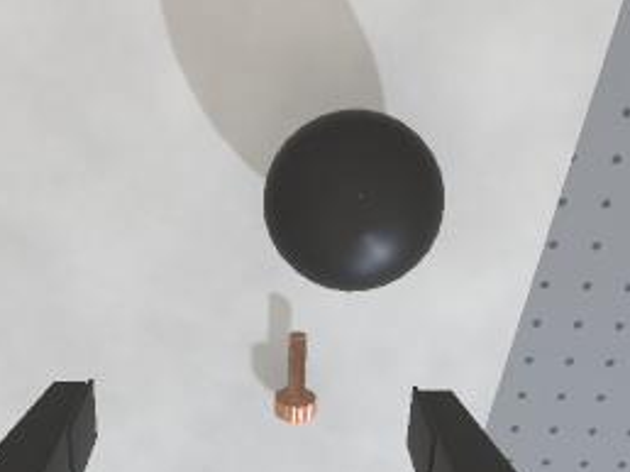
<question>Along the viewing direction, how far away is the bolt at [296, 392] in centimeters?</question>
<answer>approximately 33 centimetres</answer>
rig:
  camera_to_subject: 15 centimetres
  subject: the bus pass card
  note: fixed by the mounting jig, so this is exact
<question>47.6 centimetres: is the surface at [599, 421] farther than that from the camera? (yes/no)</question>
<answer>no</answer>
